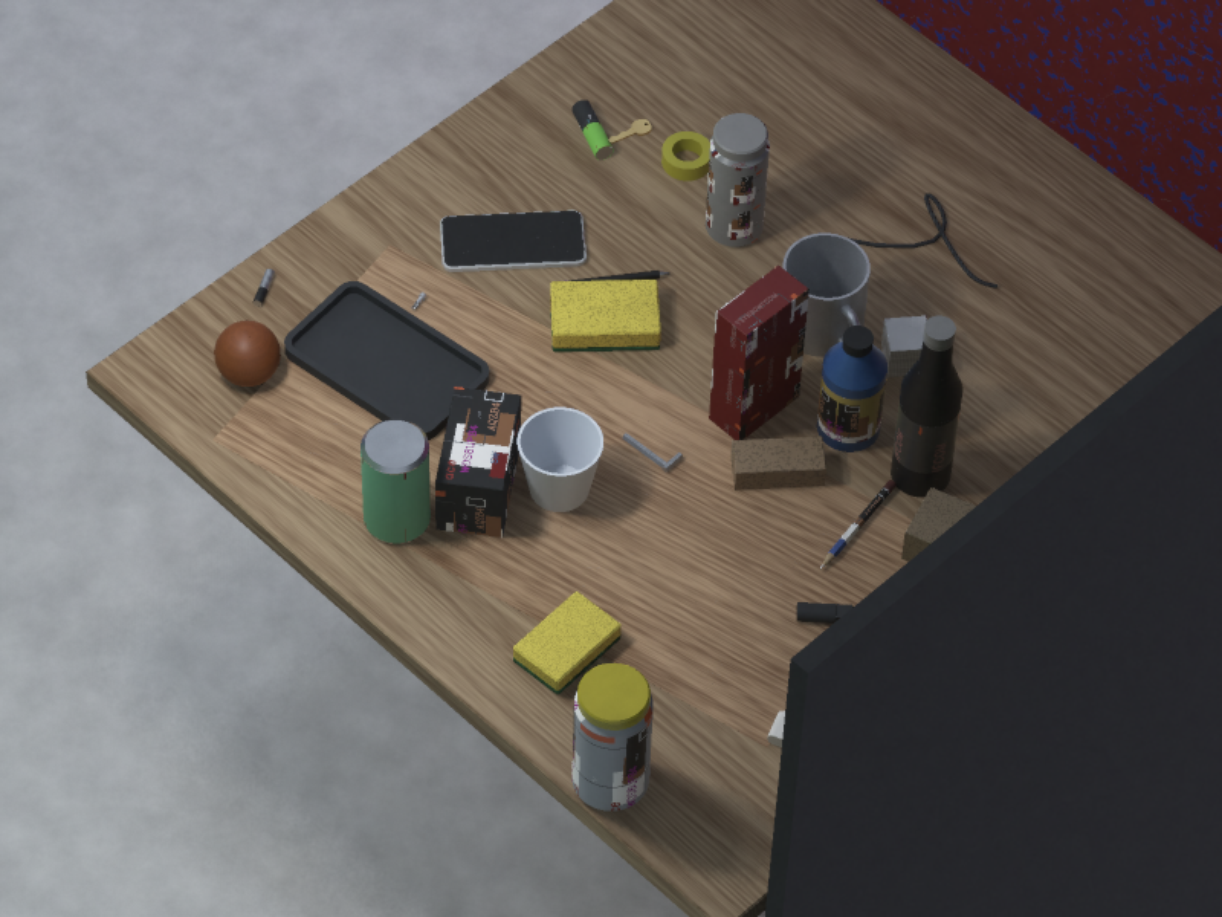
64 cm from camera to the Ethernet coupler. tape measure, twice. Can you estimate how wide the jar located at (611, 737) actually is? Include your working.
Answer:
Distance from the camera: about 387.5 cm
Edges: (574, 735), (652, 739)
Size in the image = sqrt((652 - 574)^2 + (739 - 735)^2) = 78 px
Focal length: about 4220 px
Real size = distance from the camera * size in the image / focal length = 387.5 * 78 / 4220 = 7.2 cm
